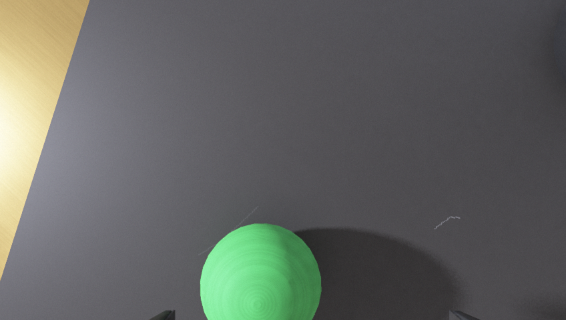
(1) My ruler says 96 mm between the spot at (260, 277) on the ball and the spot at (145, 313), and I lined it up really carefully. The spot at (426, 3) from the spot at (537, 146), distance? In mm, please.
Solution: 105
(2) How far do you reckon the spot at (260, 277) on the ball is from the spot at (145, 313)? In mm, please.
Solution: 96
